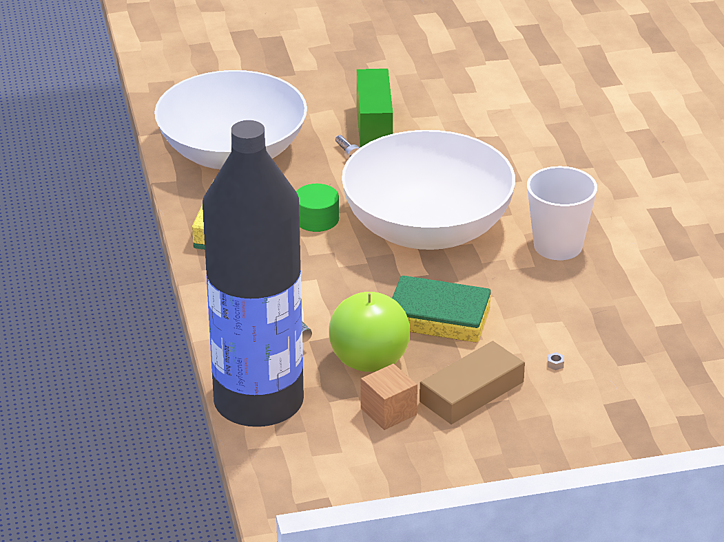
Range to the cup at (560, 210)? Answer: 219 cm
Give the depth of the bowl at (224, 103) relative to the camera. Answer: 245 cm
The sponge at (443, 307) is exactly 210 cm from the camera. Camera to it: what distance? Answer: 210 cm
